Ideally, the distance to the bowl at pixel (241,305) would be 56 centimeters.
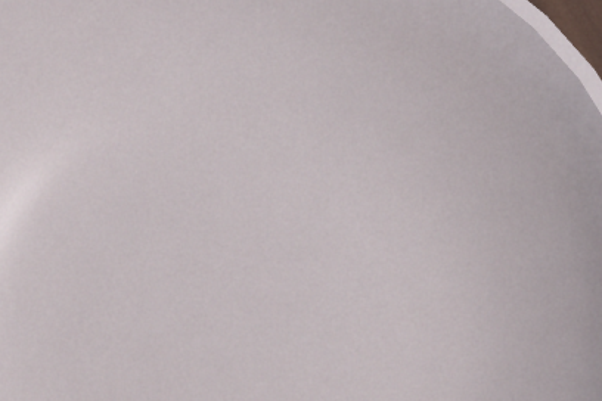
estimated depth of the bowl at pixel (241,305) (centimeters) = 44.5
